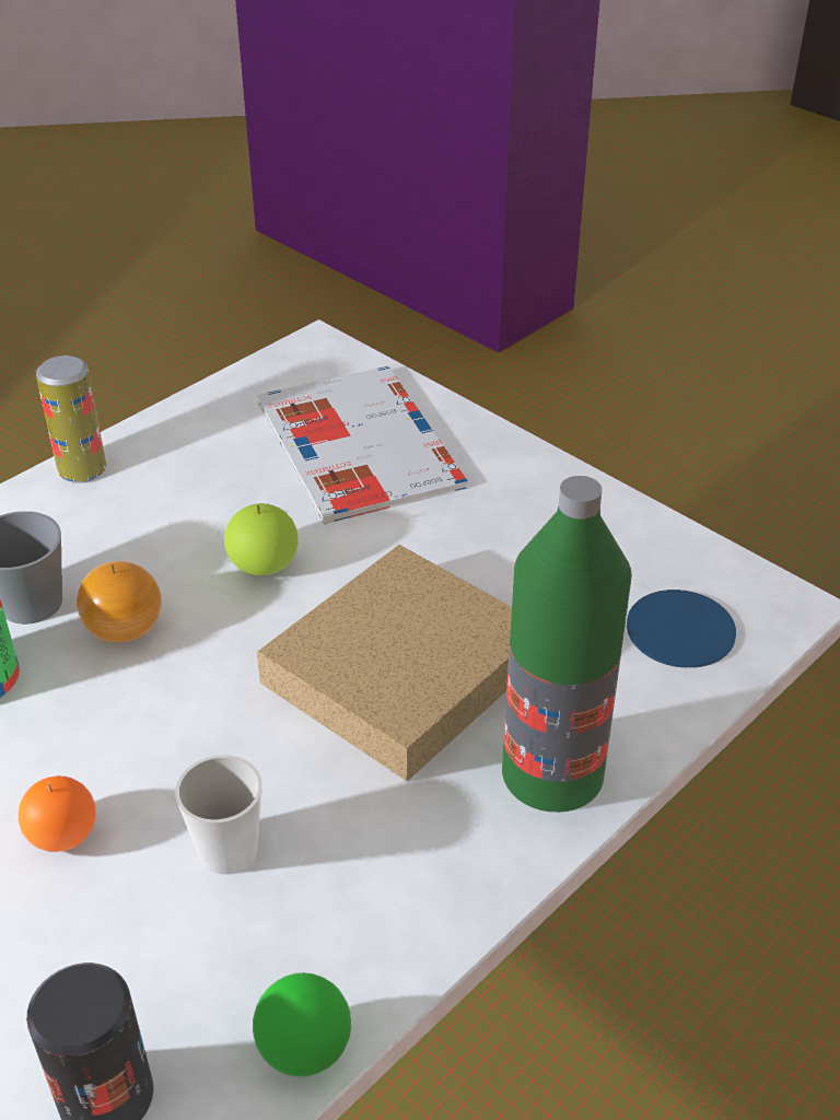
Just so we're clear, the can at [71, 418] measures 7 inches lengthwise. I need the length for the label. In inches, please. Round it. 7 inches
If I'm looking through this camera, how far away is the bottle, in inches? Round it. roughly 52 inches
